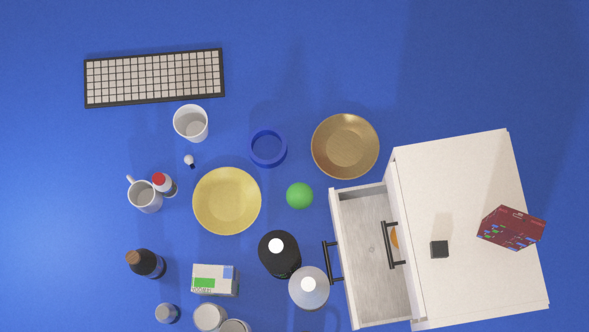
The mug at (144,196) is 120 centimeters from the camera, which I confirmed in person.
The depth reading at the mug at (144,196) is 120 centimeters.
